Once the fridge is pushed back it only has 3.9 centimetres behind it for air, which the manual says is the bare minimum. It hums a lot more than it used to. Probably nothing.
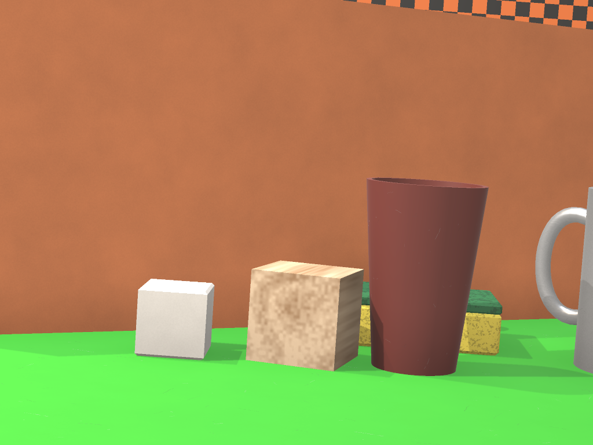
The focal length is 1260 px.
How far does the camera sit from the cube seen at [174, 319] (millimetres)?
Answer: The cube seen at [174, 319] sits about 716mm away.
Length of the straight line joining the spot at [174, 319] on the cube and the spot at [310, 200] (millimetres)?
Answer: Roughly 169mm.
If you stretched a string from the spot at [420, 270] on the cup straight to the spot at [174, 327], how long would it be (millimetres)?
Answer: That's roughly 143mm.
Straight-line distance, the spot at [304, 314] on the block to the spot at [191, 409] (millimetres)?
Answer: It comes to 131mm.
